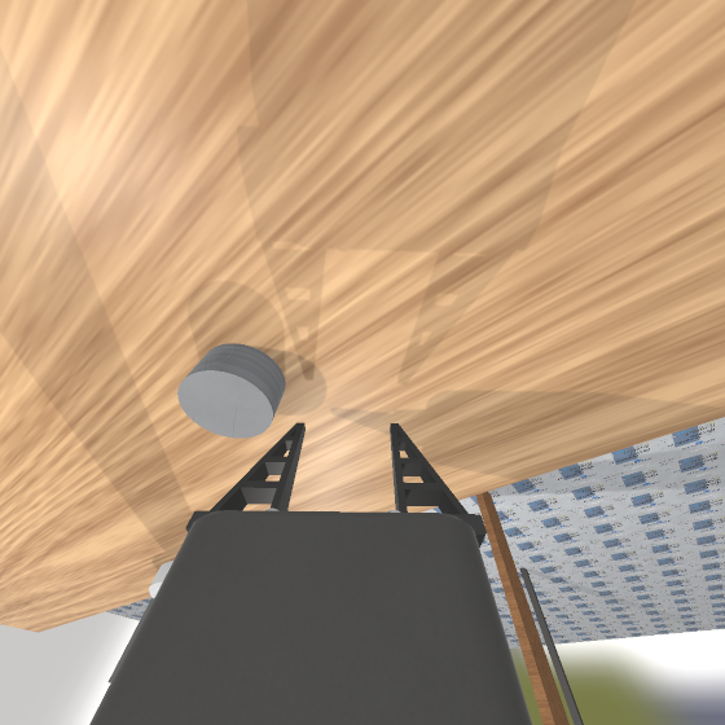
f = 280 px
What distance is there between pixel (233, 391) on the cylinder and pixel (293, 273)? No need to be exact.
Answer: about 0.05 m
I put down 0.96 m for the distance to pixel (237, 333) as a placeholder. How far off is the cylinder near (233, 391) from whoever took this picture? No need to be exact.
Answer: about 0.11 m
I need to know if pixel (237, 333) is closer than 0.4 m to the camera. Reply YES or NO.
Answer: YES
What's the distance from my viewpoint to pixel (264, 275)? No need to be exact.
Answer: about 0.11 m
